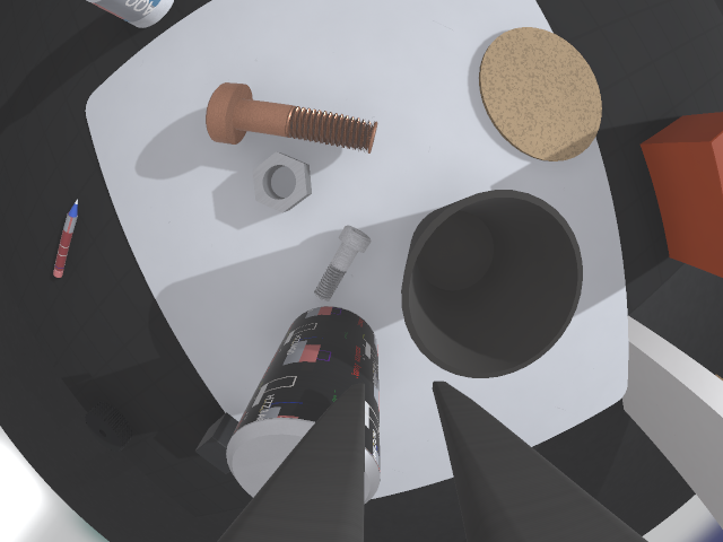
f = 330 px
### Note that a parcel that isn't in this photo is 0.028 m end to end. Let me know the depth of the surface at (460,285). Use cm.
Somewhere near 21.2 cm.

